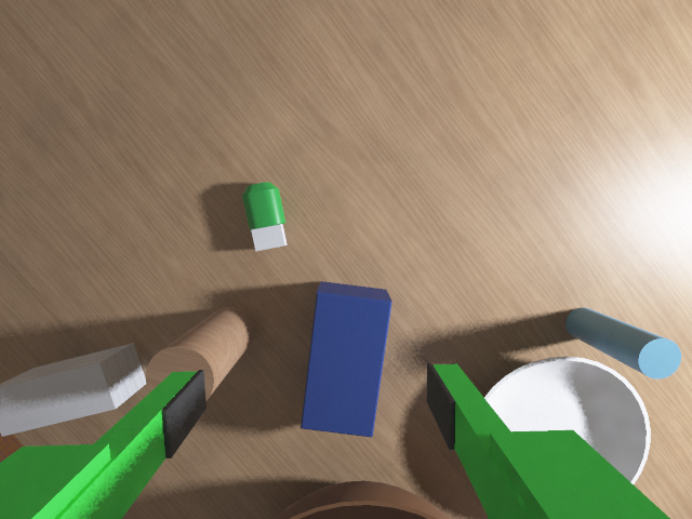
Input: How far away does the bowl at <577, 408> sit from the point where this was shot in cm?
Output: 29.1 cm.
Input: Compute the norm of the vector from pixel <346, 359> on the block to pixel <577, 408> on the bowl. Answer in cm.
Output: 20 cm.
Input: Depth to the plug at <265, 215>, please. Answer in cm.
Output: 25.9 cm.
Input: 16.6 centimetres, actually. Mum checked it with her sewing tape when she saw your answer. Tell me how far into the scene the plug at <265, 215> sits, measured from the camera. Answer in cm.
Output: 16.6 cm.
